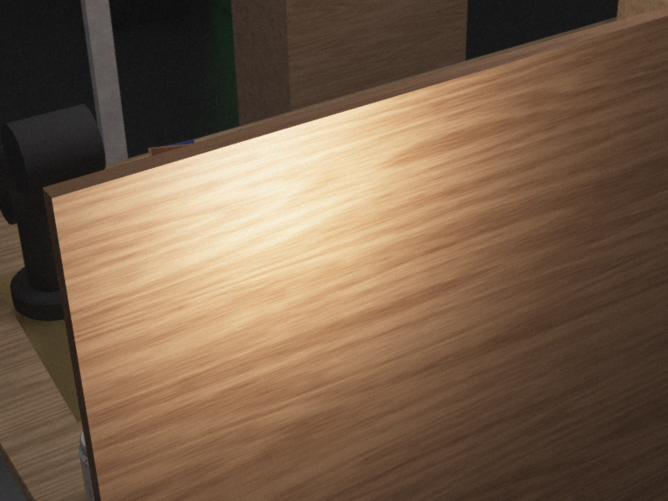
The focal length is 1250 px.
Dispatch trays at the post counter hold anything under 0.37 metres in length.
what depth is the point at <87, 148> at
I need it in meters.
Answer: About 1.6 metres.
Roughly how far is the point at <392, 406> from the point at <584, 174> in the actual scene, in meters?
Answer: About 0.31 metres.
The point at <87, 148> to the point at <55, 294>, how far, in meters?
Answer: About 0.3 metres.
